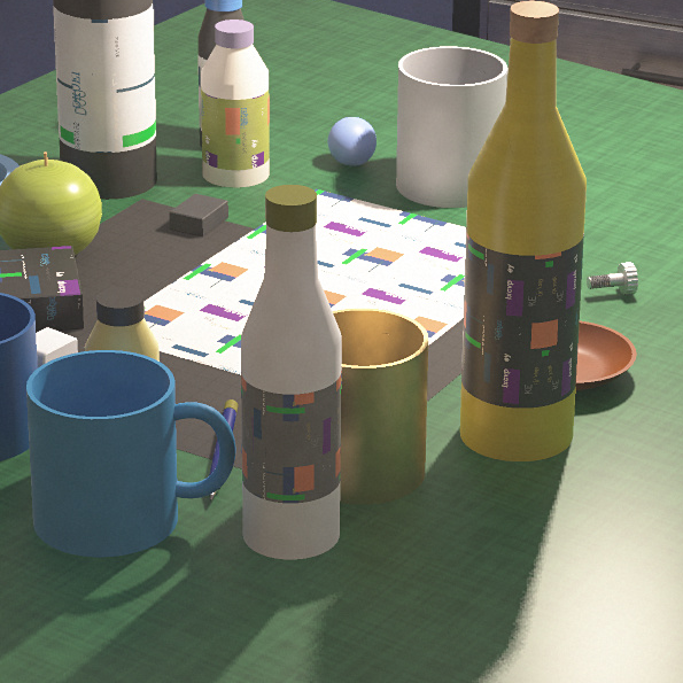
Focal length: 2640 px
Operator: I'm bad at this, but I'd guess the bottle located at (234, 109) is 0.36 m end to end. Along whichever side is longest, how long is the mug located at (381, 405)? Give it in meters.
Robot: around 0.12 m
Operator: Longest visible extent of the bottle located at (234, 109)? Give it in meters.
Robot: It measures roughly 0.13 m.
